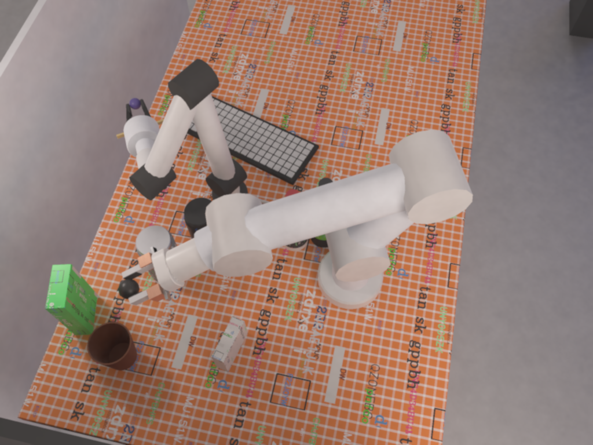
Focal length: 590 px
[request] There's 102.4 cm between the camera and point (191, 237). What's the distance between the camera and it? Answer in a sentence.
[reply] That's 102.4 cm.
